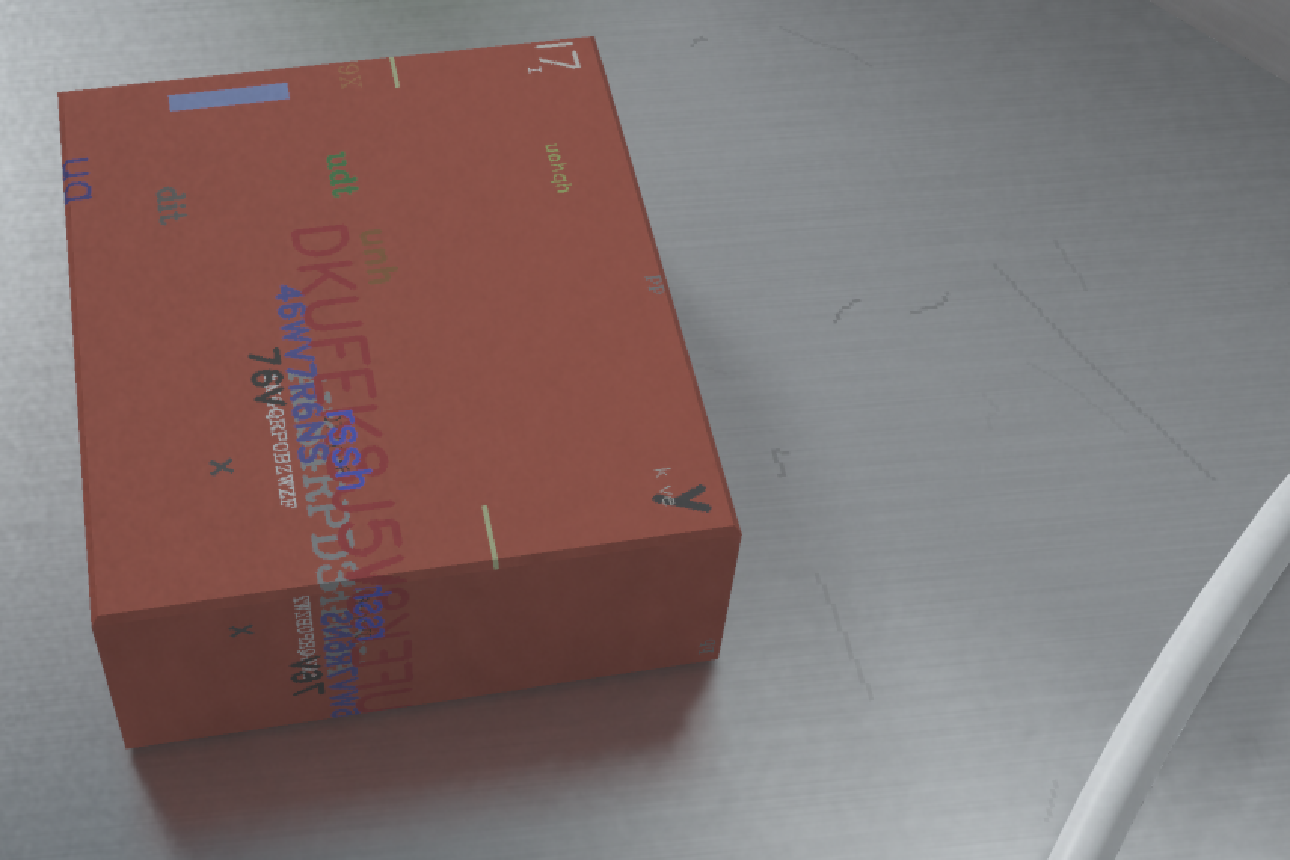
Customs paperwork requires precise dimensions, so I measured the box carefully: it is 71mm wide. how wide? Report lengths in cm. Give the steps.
Real size = 7.1 cm (given)
No estimate is needed, so the answer is 7.1 cm.
